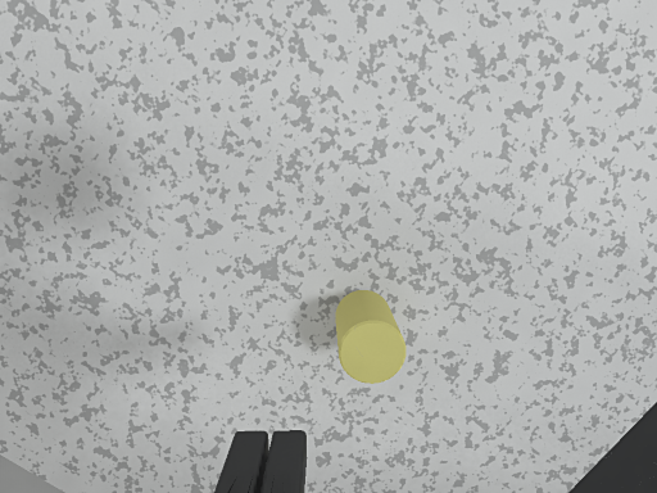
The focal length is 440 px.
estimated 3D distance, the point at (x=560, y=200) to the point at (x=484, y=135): 5 centimeters.
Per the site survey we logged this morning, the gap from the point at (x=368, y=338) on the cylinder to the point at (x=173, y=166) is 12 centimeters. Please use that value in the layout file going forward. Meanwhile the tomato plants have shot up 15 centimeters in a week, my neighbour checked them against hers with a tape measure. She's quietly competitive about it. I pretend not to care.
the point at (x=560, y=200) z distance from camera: 21 centimeters.
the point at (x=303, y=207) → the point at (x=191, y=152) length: 6 centimeters.
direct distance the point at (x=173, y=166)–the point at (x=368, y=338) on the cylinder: 12 centimeters.
